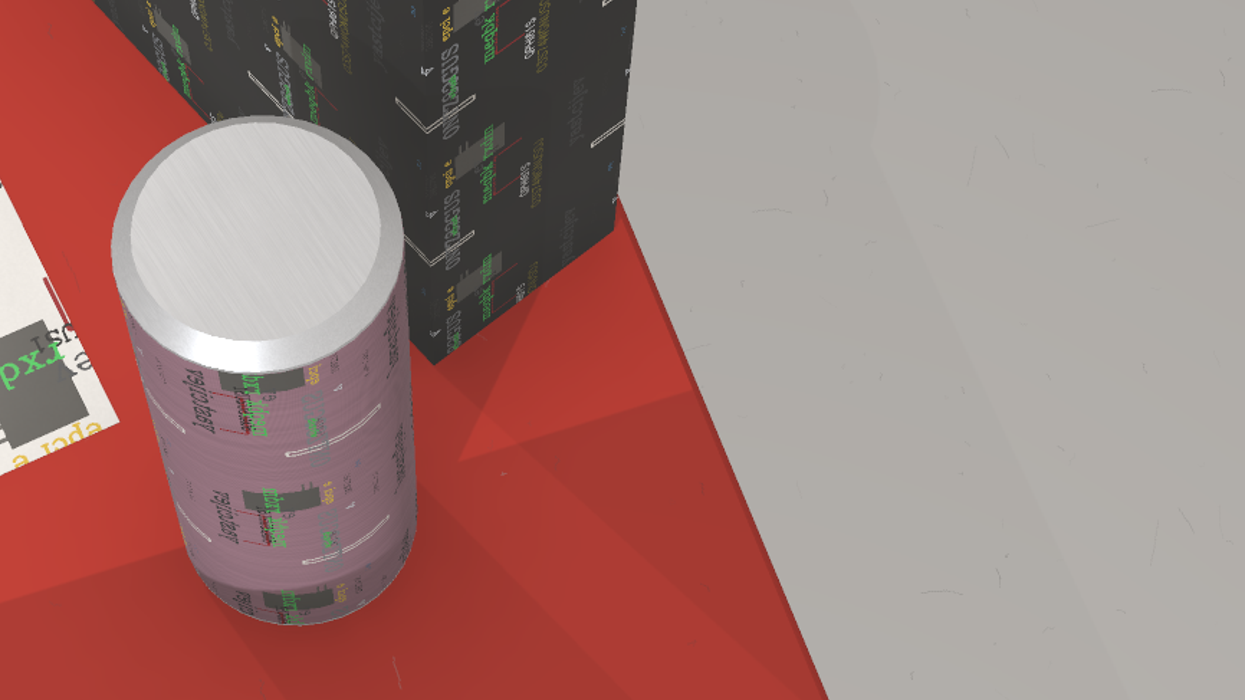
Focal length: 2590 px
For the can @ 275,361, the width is 0.051 meters.
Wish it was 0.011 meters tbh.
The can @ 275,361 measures 0.051 meters across.
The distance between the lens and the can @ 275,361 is 0.457 meters.
